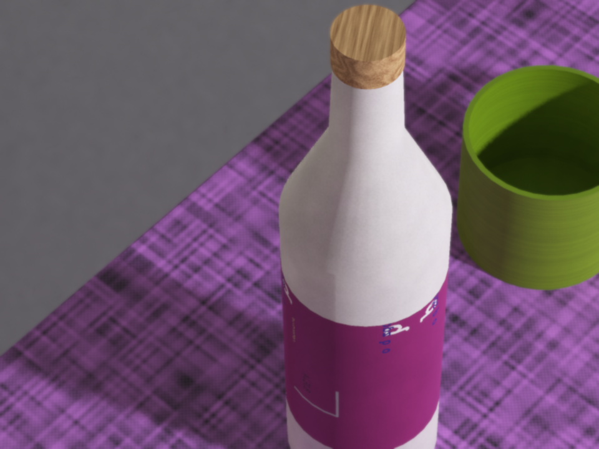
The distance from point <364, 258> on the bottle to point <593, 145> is 29cm.
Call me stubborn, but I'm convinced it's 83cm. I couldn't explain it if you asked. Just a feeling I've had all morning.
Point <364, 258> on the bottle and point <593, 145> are 29cm apart.
